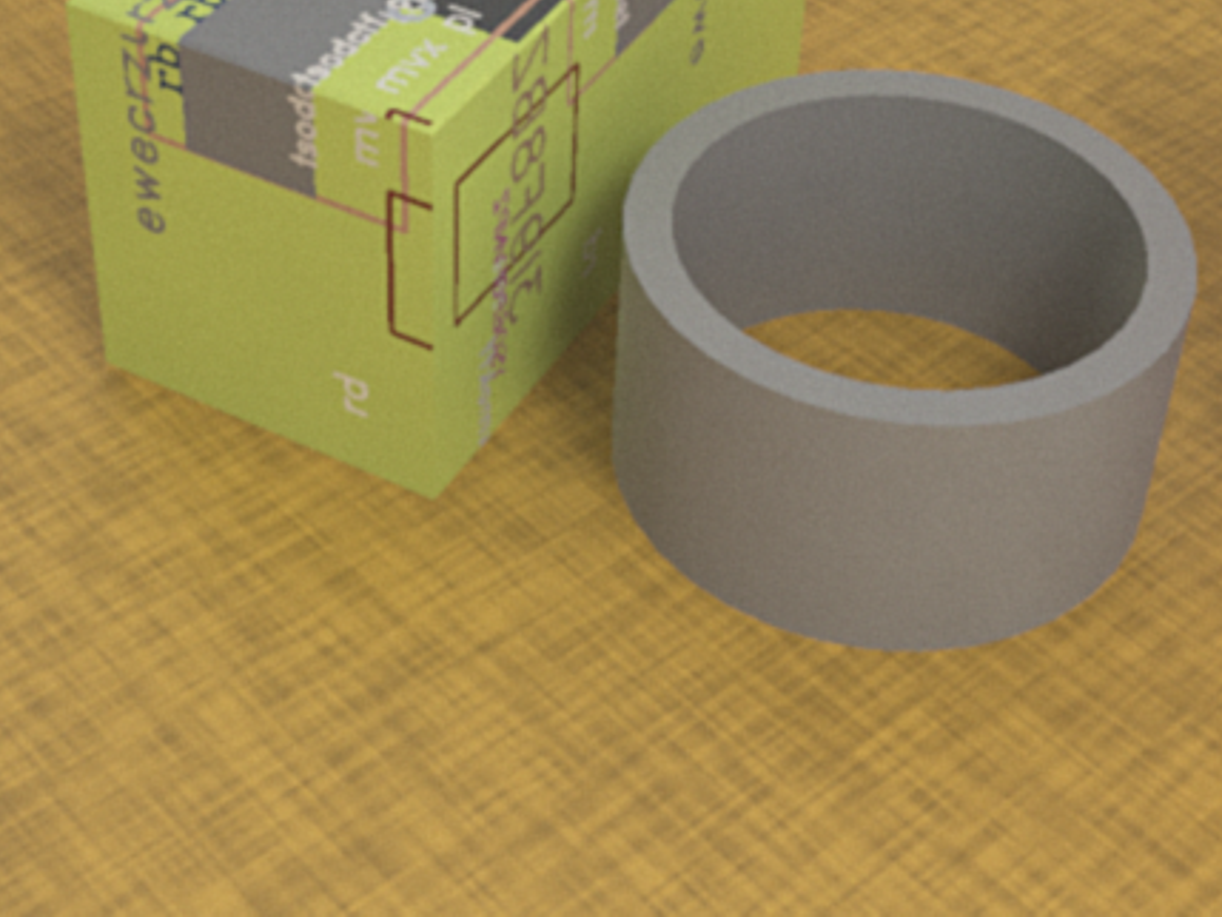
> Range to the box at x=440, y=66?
Somewhere near 37.7 cm.
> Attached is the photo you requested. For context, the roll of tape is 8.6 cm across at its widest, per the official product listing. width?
8.6 cm wide.
